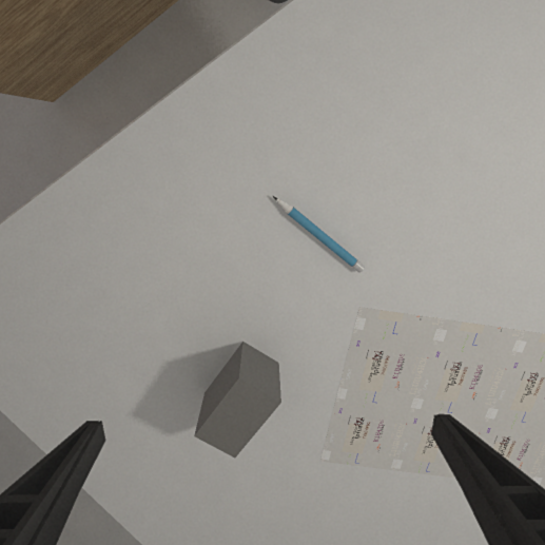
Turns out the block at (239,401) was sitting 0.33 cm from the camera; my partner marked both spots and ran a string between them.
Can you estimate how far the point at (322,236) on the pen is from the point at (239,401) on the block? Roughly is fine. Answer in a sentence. It's about 18 cm.
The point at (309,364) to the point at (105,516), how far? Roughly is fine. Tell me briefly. About 160 cm.
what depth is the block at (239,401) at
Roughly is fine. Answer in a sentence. It looks closer to 37 cm, so I'd double-check that 0.33 cm.
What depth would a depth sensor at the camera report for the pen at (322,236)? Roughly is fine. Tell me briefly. Maybe 38 cm.
